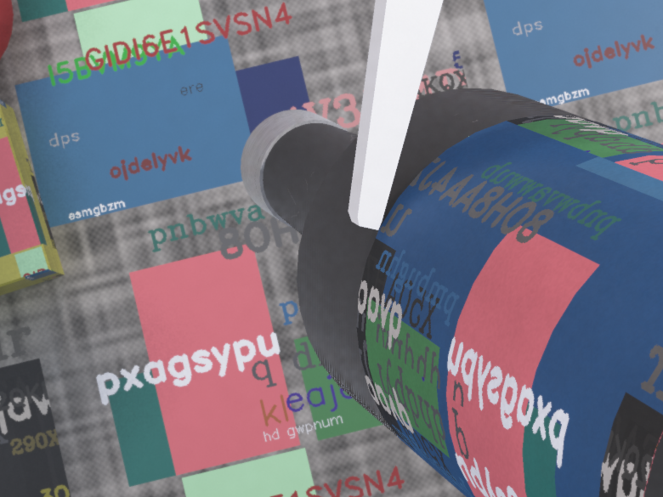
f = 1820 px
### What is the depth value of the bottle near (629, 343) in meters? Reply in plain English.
That's 0.26 m.

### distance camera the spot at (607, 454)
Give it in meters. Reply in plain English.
The camera is 0.256 m from the spot at (607, 454).

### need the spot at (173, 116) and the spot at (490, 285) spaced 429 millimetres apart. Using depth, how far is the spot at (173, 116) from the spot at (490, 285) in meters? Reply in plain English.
The distance is about 0.438 m.

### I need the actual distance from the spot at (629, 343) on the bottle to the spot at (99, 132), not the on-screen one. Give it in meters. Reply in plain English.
The distance is about 0.488 m.

